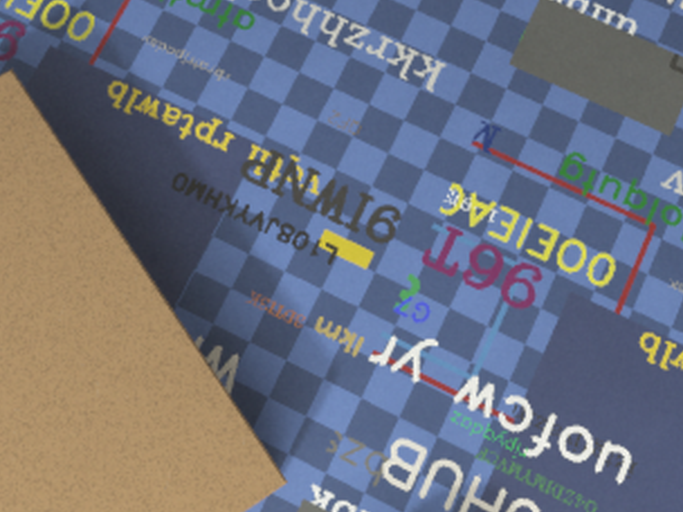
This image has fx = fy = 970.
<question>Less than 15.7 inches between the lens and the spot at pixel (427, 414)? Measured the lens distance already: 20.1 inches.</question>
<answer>No.</answer>
